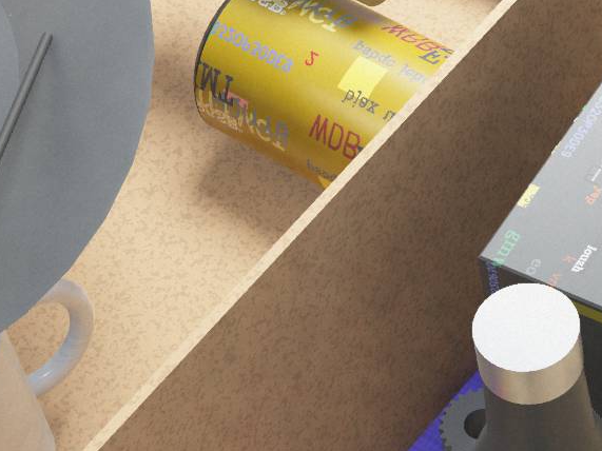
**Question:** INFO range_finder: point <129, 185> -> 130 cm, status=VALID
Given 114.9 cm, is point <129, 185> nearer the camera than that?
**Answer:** Nope.

